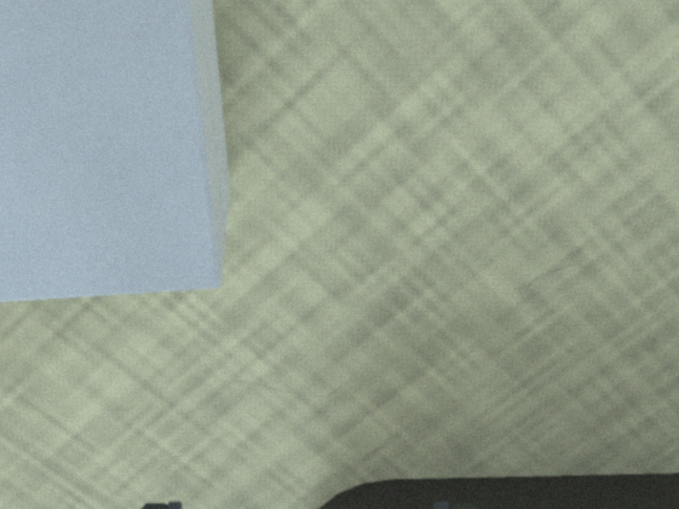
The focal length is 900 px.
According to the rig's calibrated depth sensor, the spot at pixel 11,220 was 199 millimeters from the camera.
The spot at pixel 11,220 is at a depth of 199 millimeters.
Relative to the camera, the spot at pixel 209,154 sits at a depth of 205 millimeters.
